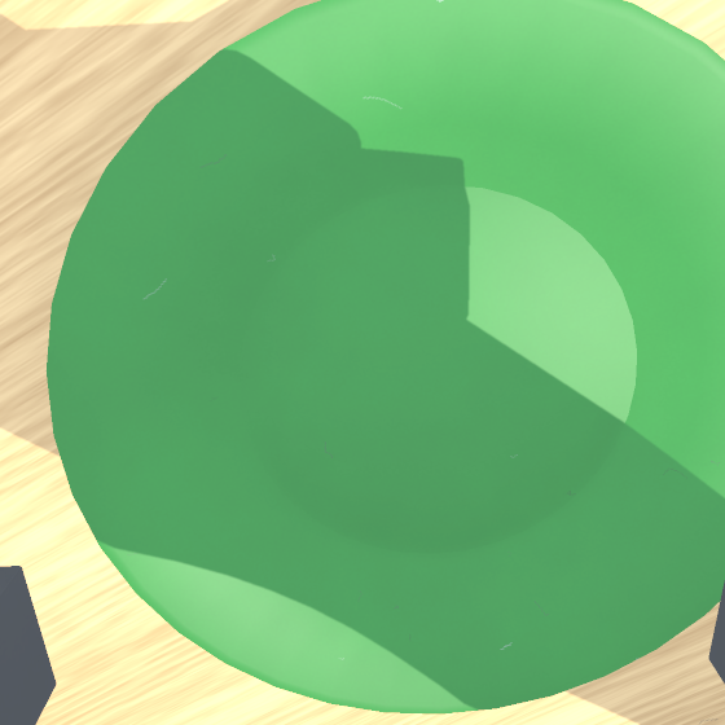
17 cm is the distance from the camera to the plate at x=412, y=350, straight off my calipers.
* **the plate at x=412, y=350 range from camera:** 17 cm
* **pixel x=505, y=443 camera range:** 18 cm
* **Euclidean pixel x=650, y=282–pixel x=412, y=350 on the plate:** 6 cm
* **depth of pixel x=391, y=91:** 14 cm
